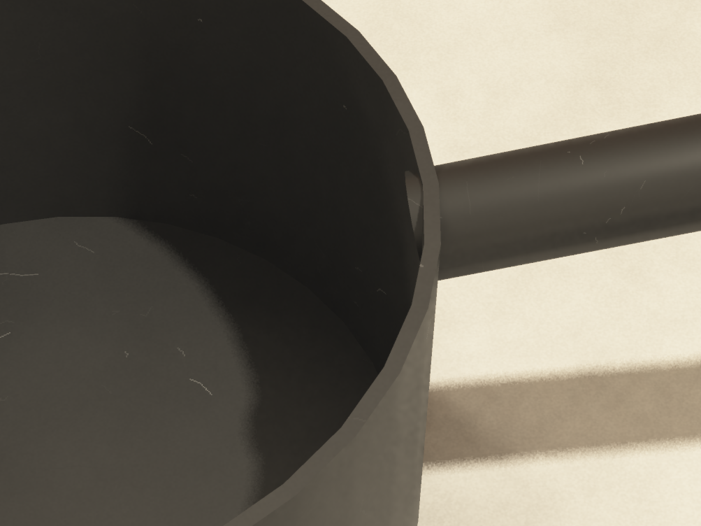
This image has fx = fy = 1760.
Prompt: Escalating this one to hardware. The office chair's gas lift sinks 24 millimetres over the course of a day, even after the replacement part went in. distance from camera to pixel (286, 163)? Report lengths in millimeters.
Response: About 400 millimetres

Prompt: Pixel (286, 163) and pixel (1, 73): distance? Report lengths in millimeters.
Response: About 69 millimetres

